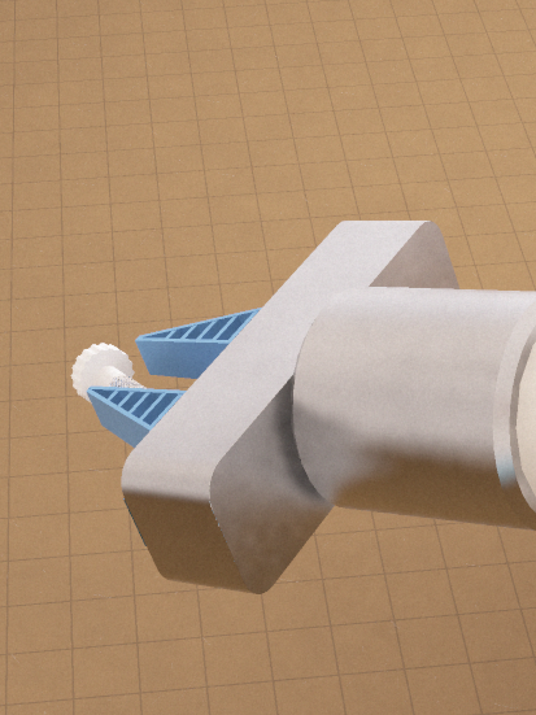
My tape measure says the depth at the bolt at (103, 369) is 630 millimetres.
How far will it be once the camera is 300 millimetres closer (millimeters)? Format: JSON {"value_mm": 330}
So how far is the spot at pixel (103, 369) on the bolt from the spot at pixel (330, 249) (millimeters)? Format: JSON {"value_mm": 92}
